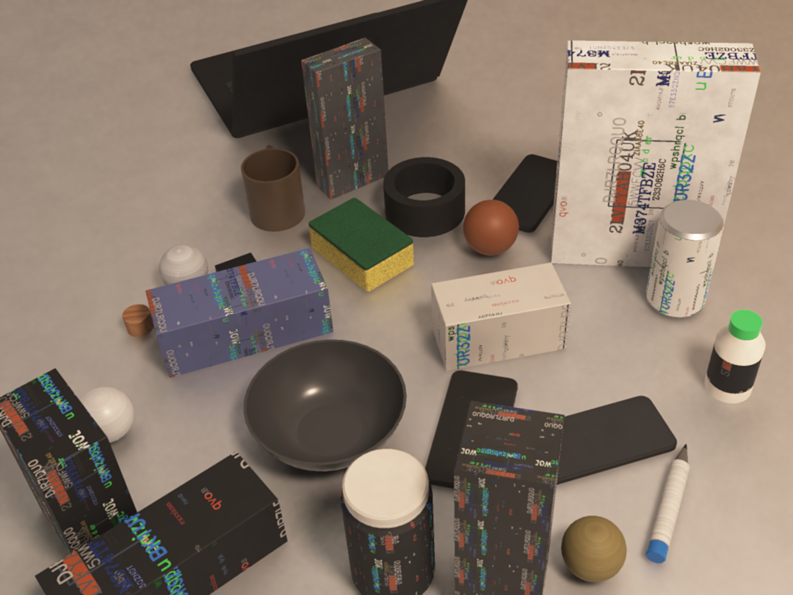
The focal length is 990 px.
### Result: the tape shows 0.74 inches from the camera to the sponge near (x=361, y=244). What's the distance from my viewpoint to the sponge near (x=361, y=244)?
It looks closer to 45.7 inches, so I'd double-check that 0.74 inches.

